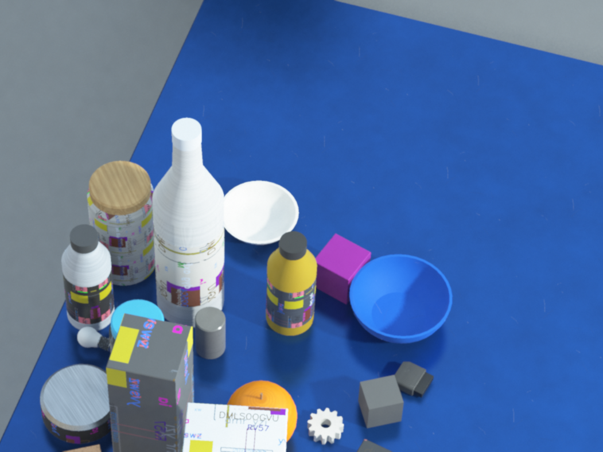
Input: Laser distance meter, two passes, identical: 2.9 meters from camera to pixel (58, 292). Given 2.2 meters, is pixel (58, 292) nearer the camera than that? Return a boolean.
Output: False
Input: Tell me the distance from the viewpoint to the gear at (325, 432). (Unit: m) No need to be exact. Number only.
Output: 2.1
